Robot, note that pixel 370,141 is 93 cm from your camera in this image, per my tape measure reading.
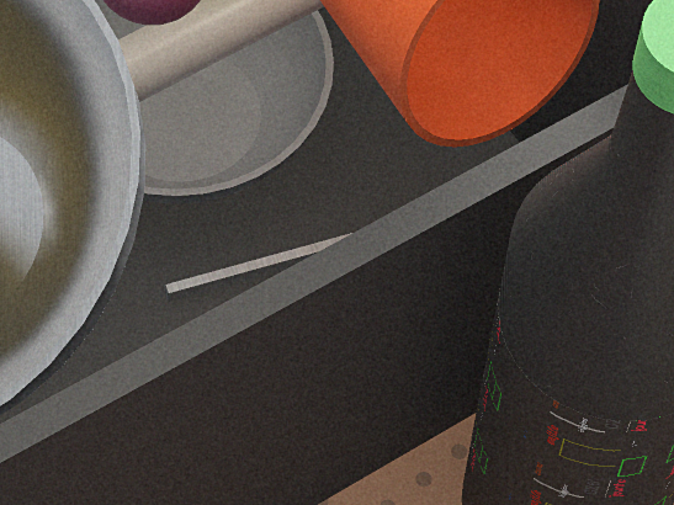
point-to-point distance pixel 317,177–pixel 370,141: 2.9 cm
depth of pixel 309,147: 92.8 cm
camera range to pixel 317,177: 92 cm
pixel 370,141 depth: 93 cm
